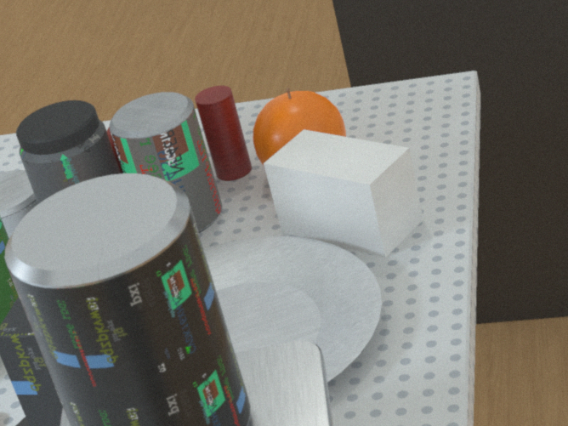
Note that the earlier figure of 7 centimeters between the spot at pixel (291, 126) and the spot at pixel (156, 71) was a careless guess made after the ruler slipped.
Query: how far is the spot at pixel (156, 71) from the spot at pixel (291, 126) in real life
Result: About 235 centimeters, straight-line.
